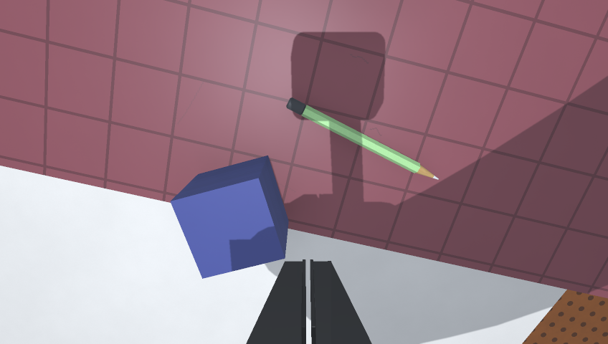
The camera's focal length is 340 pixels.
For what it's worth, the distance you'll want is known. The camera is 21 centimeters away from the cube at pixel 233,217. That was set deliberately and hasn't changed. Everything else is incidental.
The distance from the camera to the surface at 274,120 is 25 centimeters.
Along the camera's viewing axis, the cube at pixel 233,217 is 21 centimeters out.
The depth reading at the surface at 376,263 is 28 centimeters.
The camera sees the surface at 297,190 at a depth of 27 centimeters.
